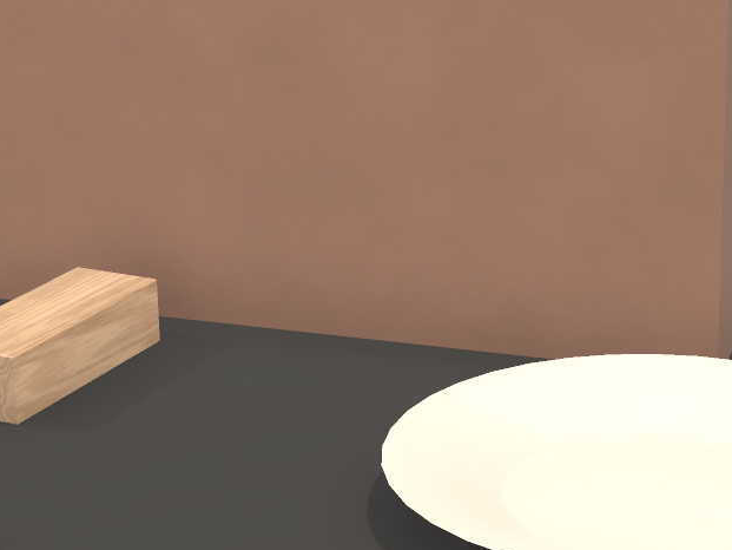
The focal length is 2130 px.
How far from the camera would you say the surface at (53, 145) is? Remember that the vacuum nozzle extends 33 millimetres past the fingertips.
The surface at (53, 145) has a depth from the camera of 940 millimetres.

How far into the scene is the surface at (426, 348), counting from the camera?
Relative to the camera, the surface at (426, 348) sits at a depth of 902 millimetres.

